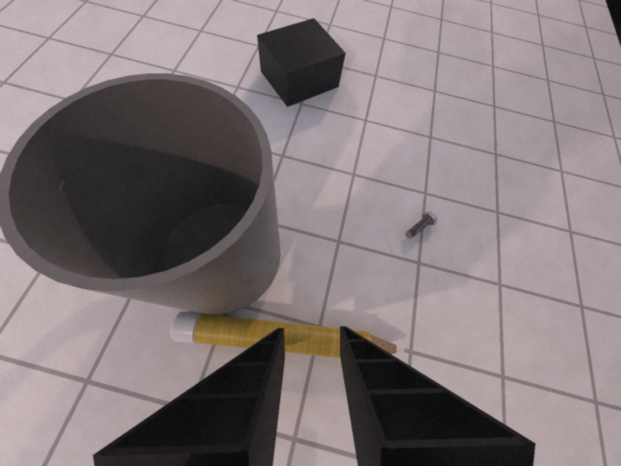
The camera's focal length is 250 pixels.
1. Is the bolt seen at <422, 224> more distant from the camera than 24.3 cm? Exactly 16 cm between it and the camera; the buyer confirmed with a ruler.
no
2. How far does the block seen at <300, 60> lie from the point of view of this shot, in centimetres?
The depth is 17.4 cm.
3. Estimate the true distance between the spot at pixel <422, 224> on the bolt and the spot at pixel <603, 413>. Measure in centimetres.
13.5 cm
